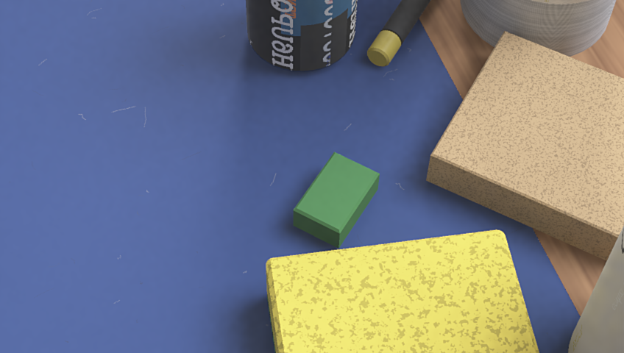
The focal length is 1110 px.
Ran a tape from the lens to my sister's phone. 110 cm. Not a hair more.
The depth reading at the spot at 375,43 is 53 cm.
